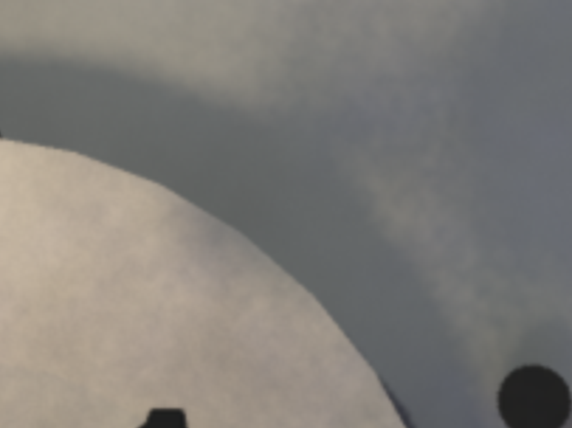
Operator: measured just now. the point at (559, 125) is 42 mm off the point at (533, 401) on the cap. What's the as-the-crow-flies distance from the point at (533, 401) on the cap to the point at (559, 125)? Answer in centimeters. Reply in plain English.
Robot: Based on your figure, 4.2 centimeters.
